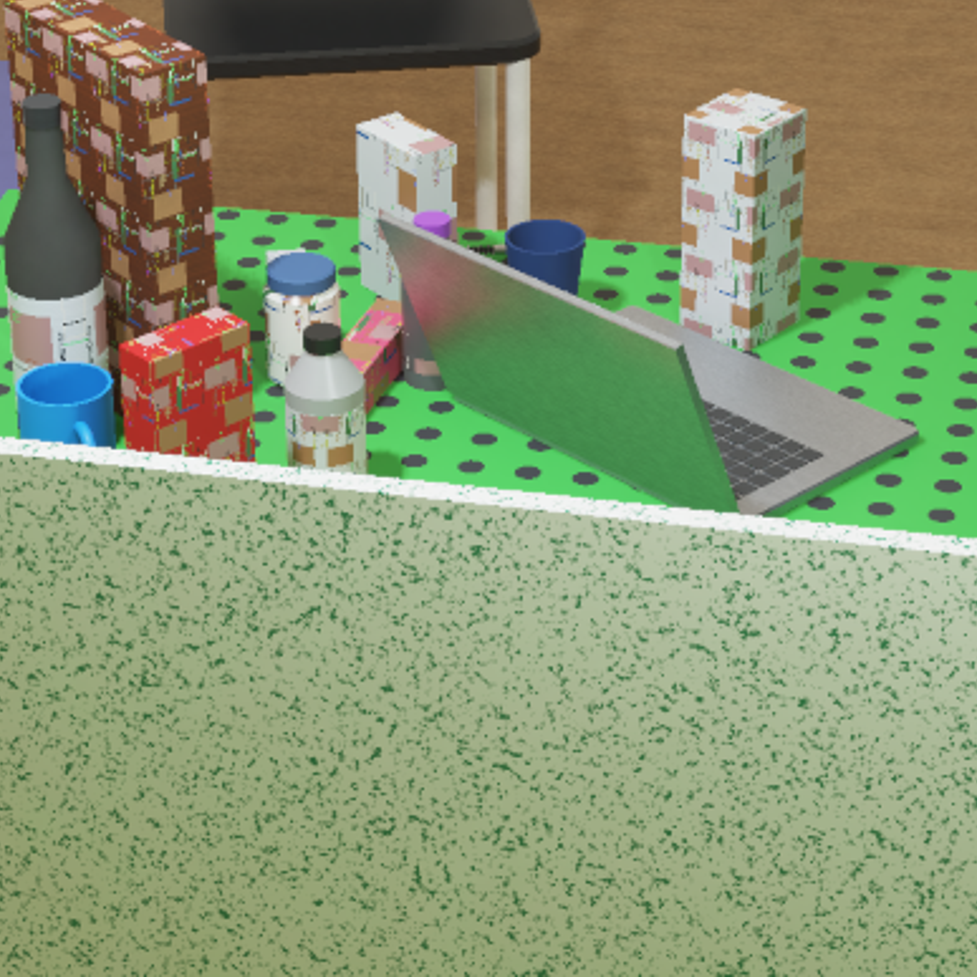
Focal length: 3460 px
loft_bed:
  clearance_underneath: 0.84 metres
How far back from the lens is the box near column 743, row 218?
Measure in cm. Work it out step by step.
Physical size ≈ 21.2 cm
Endpoints: (737, 346), (746, 92)
Size in the image = sqrt((746 - 737)^2 + (346 - 92)^2) = 254 px
Distance = focal length * physical size / size in the image = 3460 * 21.2 / 254 = 288.8 cm
